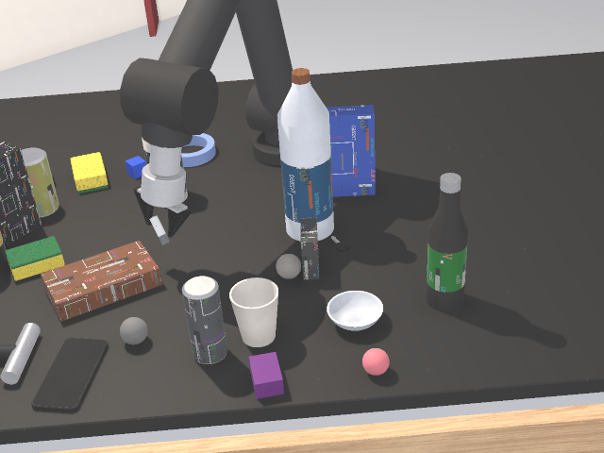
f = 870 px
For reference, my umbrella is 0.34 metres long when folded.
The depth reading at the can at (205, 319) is 1.27 metres.
